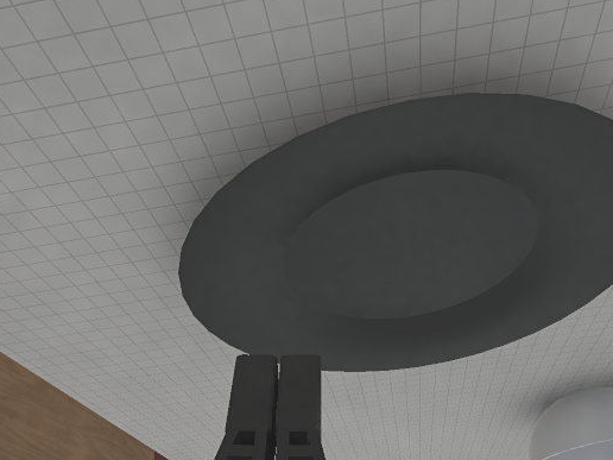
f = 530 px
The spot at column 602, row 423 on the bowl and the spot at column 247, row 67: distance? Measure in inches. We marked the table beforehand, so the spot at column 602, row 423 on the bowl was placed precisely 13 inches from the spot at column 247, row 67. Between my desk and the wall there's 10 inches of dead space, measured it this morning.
13
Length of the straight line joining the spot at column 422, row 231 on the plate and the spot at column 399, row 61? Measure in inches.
3
